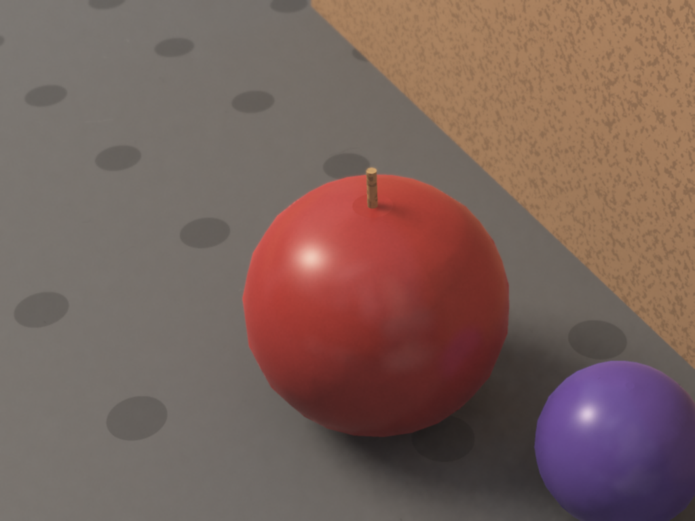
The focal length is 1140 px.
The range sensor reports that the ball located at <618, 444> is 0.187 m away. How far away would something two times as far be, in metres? 0.374 m
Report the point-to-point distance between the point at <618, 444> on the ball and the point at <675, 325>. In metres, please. 0.059 m
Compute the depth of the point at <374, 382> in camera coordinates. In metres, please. 0.199 m
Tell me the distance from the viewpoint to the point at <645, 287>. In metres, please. 0.244 m
